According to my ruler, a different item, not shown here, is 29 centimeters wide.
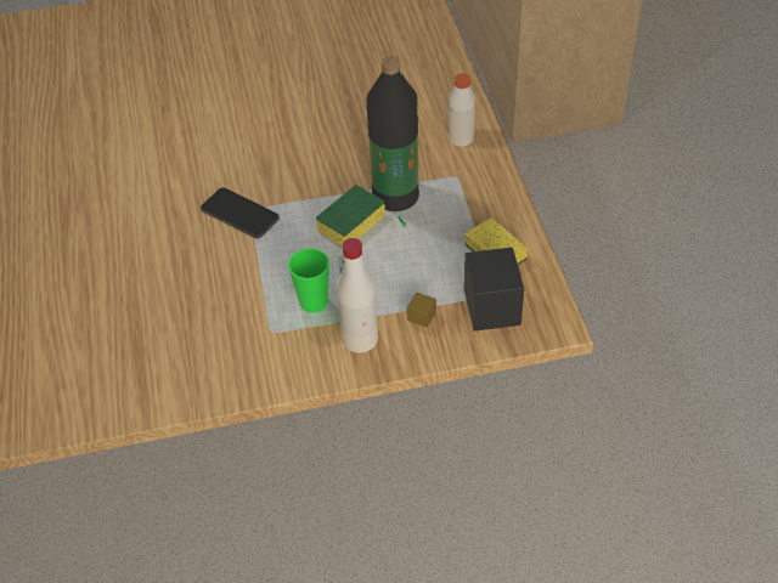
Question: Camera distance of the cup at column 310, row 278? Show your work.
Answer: Real span ≈ 6.0 cm
Endpoints: (292, 280), (328, 280)
Span in pixels = 328 − 292 = 36 px
Focal length ≈ 1120 px
Depth = focal length × real span / span in pixels = 1120 × 6.0 / 36 = 186.7 cm
